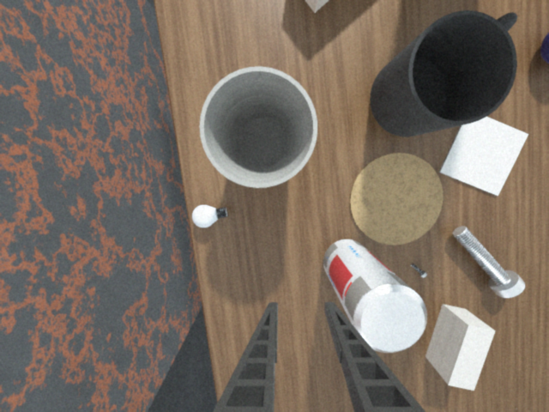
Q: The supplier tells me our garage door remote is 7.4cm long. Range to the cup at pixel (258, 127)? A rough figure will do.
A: roughly 31cm
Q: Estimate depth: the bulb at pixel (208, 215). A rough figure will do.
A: roughly 30cm
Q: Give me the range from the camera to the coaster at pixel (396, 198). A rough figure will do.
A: roughly 32cm
